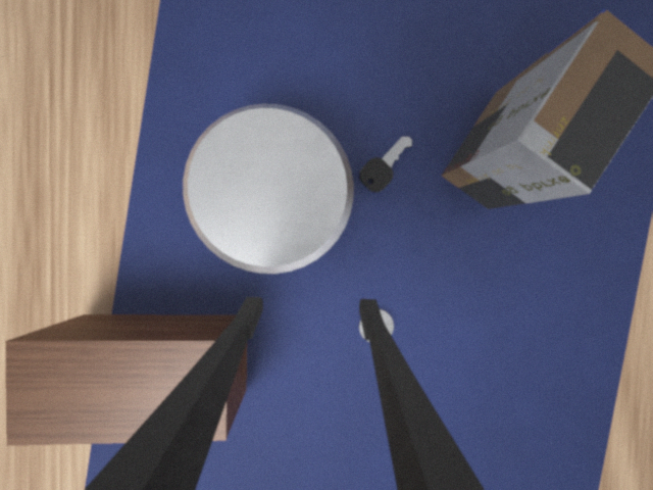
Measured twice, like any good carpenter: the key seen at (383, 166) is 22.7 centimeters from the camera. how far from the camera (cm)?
22.7
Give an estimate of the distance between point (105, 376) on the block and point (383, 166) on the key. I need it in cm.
24.9
